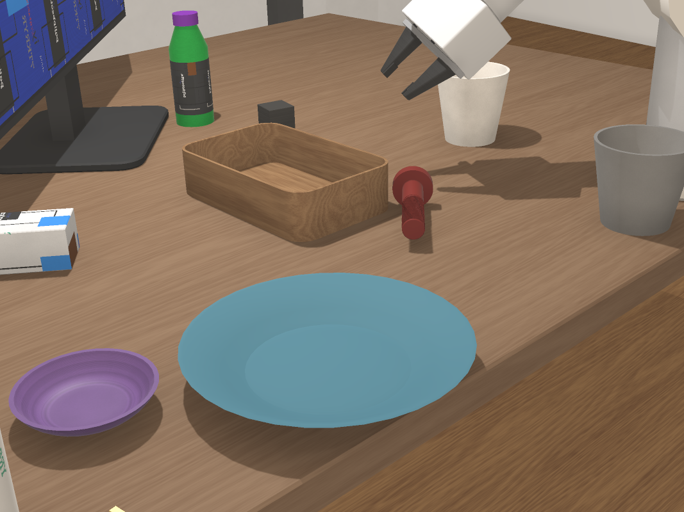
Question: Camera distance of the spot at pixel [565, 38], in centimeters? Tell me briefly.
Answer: Roughly 432.1 cm from the viewpoint.

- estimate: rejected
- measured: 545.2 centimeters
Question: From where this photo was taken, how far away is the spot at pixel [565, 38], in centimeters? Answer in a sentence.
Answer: The stated value is 545.2 cm.

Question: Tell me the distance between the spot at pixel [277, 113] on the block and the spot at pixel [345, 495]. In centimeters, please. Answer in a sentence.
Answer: I get 84 cm.

